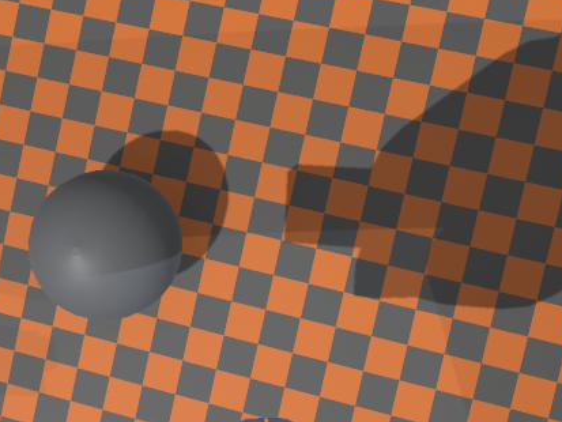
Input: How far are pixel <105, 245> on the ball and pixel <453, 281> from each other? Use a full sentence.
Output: Going straight from pixel <105, 245> on the ball to pixel <453, 281> covers 9.5 centimetres.
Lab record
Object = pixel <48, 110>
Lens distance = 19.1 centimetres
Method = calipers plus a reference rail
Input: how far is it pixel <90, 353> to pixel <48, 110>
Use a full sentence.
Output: The vector from pixel <90, 353> to pixel <48, 110> has a length of 7.4 centimetres.
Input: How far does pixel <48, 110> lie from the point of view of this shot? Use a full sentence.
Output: Seen from the camera, pixel <48, 110> lies at a depth of 19.1 centimetres.
